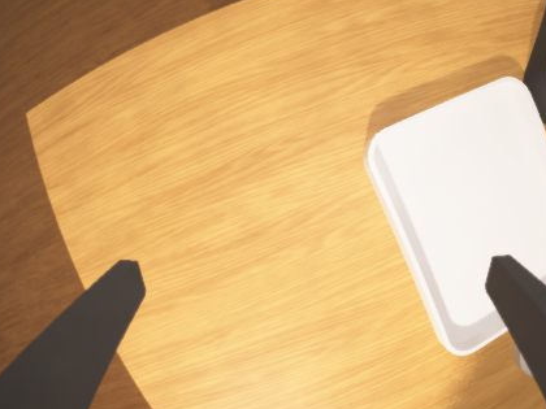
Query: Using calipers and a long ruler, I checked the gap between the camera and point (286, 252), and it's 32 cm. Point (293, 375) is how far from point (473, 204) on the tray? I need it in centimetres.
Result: 24.1 cm
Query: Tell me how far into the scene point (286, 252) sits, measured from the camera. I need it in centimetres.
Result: 32 cm
